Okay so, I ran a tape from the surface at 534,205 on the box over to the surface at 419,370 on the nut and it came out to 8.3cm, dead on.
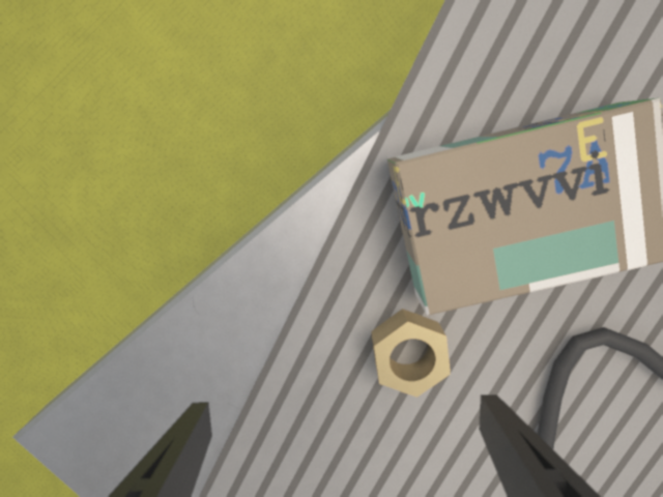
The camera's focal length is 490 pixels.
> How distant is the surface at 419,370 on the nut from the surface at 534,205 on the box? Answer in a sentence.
The distance from the surface at 534,205 on the box to the surface at 419,370 on the nut is 8.3cm.
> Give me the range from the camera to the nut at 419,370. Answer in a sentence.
Relative to the camera, the nut at 419,370 sits at a depth of 20.8cm.
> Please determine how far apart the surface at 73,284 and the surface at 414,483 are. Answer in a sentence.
The vector from the surface at 73,284 to the surface at 414,483 has a length of 122.7cm.
